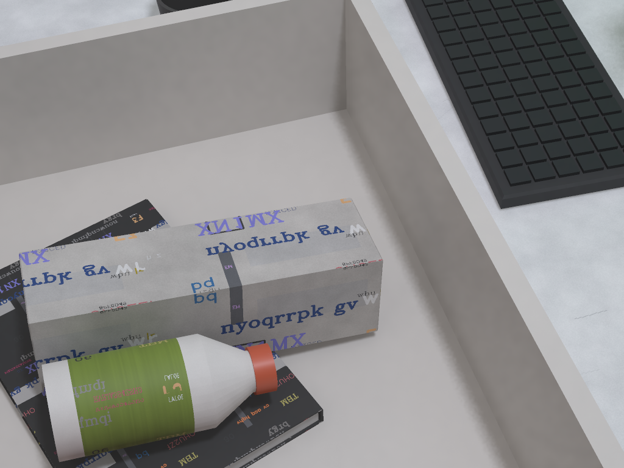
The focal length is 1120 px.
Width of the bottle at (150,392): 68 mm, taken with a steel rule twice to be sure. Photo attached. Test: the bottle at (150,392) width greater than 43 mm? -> Yes
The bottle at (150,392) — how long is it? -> Roughly 162 mm
